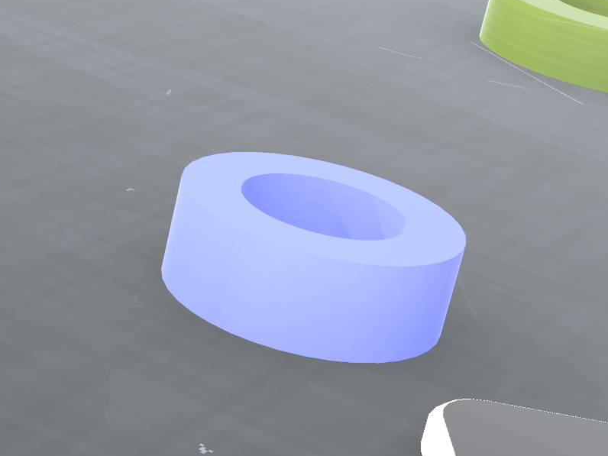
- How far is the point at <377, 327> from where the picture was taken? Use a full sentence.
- In camera coordinates, the point at <377, 327> has a depth of 324 mm.
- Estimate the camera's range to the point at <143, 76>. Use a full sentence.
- The point at <143, 76> has a depth from the camera of 464 mm.
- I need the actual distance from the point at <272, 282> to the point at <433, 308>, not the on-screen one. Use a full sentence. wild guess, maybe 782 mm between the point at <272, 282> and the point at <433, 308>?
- The direct distance between the point at <272, 282> and the point at <433, 308> works out to 32 mm.
